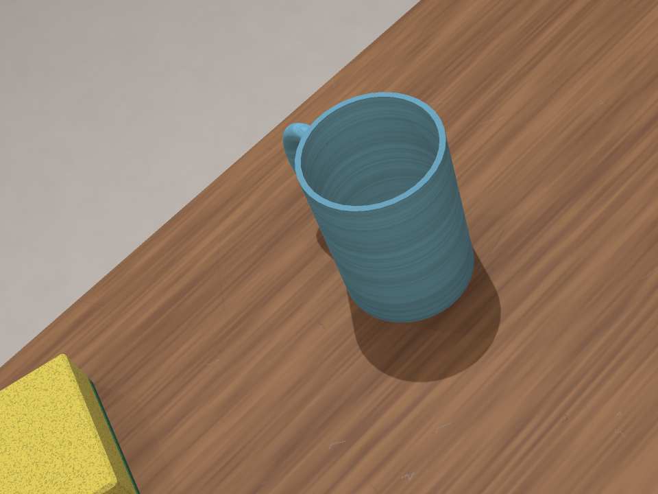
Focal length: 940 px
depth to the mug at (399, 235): 44 centimetres
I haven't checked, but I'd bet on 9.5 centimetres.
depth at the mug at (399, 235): 44 centimetres
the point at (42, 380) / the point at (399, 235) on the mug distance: 20.8 centimetres
